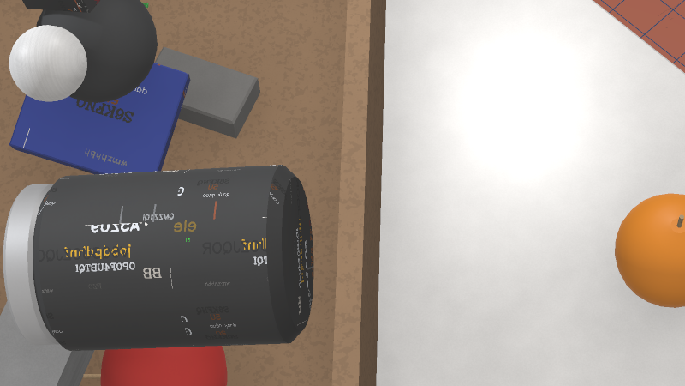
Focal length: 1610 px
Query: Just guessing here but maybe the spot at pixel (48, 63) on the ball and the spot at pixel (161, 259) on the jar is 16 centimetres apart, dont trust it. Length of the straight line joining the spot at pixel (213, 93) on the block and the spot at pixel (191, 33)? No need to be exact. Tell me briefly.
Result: About 6 centimetres apart.
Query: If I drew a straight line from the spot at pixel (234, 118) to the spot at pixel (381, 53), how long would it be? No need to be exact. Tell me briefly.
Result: Estimated: 9 centimetres.
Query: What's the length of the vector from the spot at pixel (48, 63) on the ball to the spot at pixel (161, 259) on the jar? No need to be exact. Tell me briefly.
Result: Estimated: 14 centimetres.
